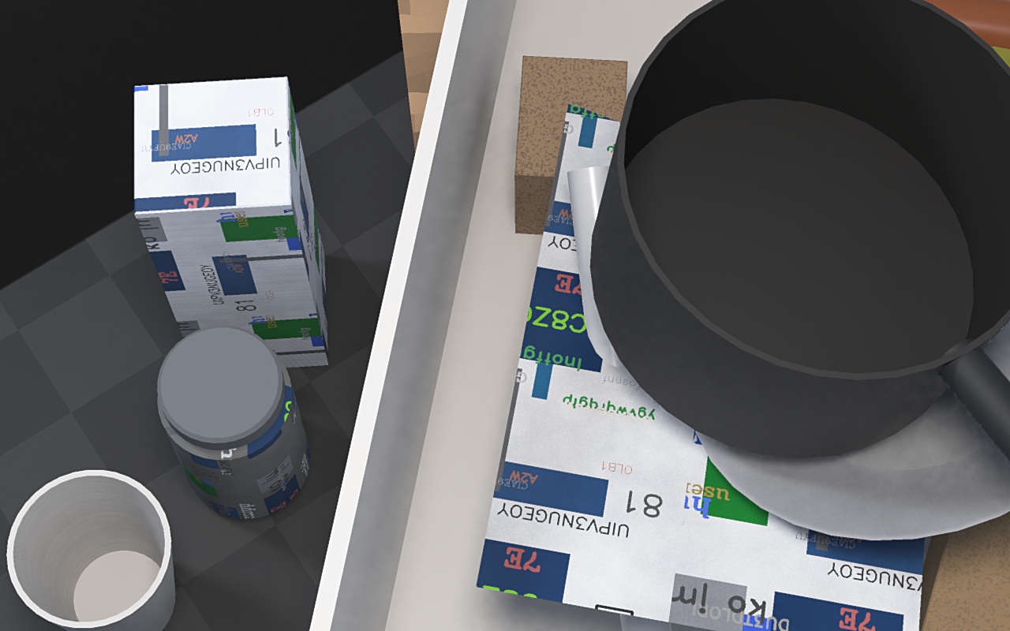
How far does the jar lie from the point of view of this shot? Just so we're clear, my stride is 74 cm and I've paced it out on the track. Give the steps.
True size ≈ 6.6 cm
Edges: (171, 443), (296, 401)
Size in the image = √((296 - 171)² + (443 - 401)²) = 132 px
Focal length ≈ 2190 px
Distance from the camera = focal length × true size / size in the image = 2190 × 6.6 / 132 = 109.5 cm
